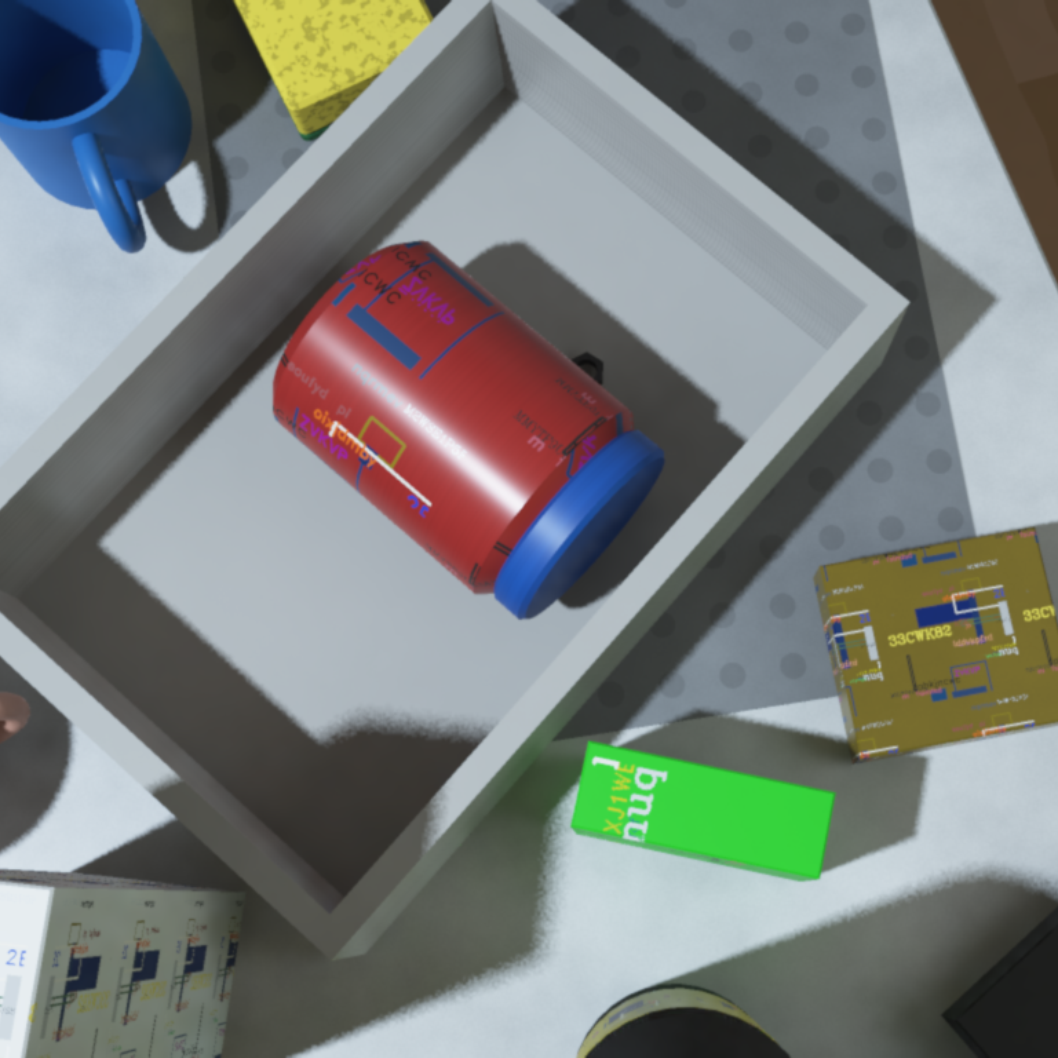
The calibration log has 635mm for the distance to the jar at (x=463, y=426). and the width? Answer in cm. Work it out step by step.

Distance = 63.5 cm, as given
Opposite edges: (385, 515), (539, 335)
Size in pixels = √((539 − 385)² + (515 − 335)²) = 237 px
Focal length ≈ 1800 px
Real size = distance × size in pixels ÷ focal length = 63.5 × 237 ÷ 1800 = 8.4 cm
